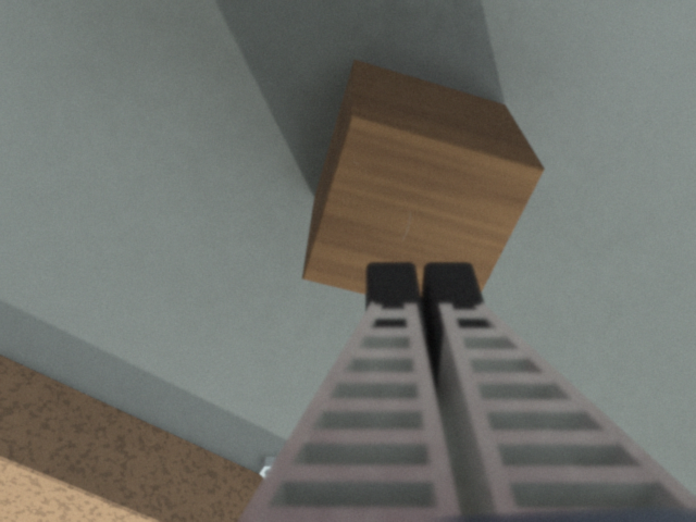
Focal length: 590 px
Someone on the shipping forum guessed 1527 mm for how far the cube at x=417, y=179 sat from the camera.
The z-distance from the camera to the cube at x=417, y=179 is 130 mm.
